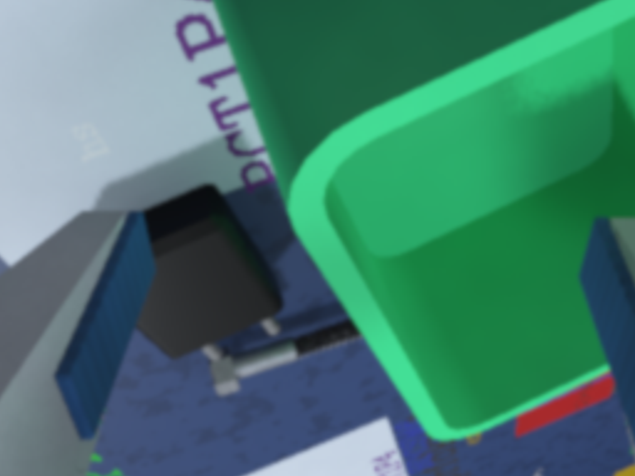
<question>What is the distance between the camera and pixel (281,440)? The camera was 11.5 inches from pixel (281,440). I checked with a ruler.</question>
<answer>11.5 inches</answer>
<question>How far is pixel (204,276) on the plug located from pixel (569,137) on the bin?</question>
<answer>4.3 inches</answer>
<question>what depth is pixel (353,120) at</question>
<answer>3.2 inches</answer>
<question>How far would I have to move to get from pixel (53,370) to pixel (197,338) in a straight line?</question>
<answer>4.2 inches</answer>
